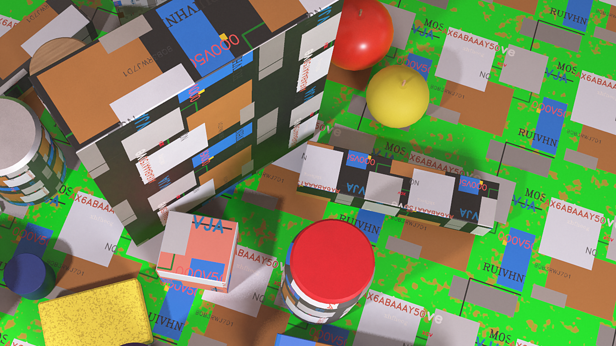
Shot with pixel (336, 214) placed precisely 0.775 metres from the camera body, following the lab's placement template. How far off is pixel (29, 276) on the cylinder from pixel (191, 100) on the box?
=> 0.278 metres
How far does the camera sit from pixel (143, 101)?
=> 0.498 metres
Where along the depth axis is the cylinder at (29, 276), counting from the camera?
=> 0.7 metres
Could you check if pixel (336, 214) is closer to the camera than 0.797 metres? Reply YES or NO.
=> YES
